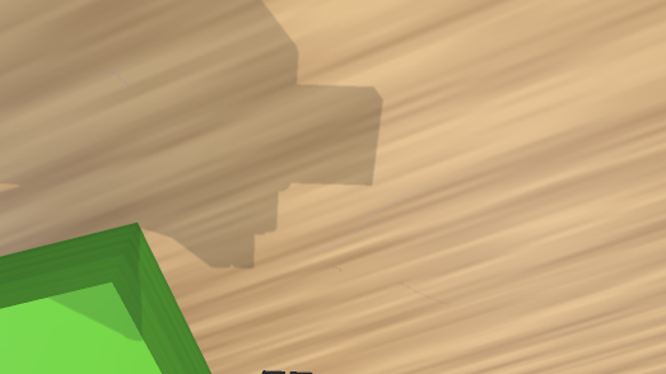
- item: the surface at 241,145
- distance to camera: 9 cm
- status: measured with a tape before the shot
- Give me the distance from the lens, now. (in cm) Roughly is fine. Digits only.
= 9
